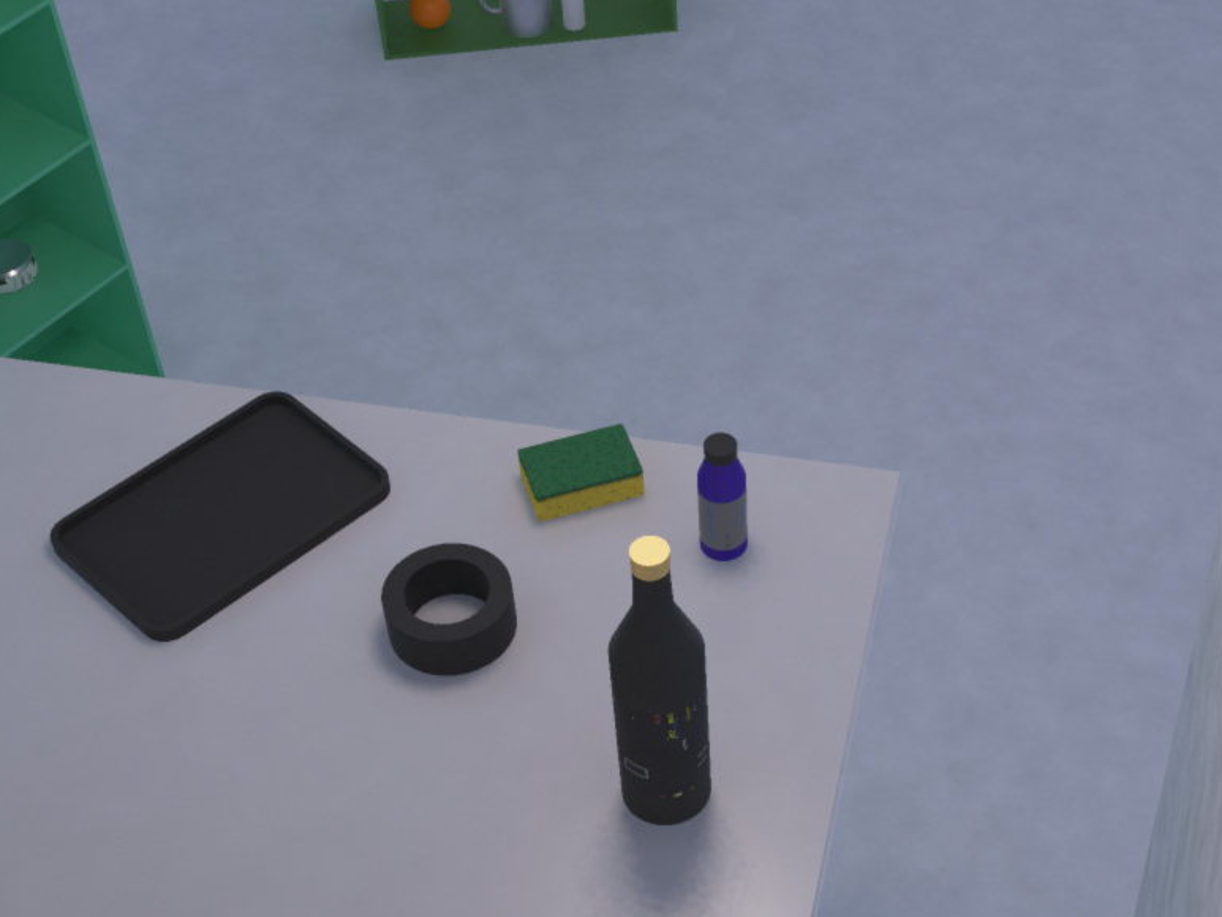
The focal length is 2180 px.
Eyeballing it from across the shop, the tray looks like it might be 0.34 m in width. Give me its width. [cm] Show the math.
Depth ≈ 205.3 cm
Edge pixels: (100, 592), (338, 433)
Size in the image = √((338 − 100)² + (592 − 433)²) = 286 px
Physical size = depth × size in the image / focal length = 205.3 × 286 / 2180 = 26.9 cm
